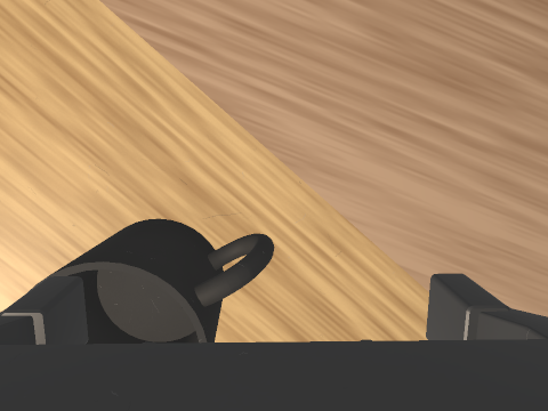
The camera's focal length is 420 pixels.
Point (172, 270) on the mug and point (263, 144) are 4.1 in apart.
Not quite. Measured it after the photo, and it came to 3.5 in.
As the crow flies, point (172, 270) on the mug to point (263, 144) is 3.5 in.
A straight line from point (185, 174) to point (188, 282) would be 3 in long.
